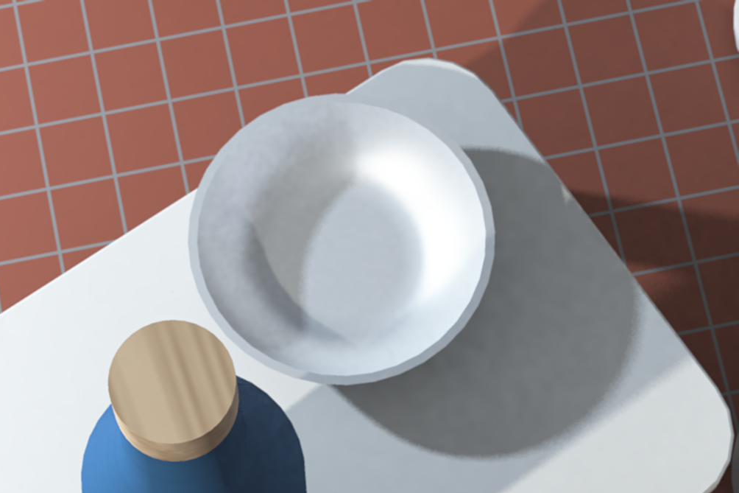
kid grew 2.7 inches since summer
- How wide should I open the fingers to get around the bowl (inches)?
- 3.8 inches or so.
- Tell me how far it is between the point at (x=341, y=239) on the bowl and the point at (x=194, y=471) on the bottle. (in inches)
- Straight line: 9.3 inches.
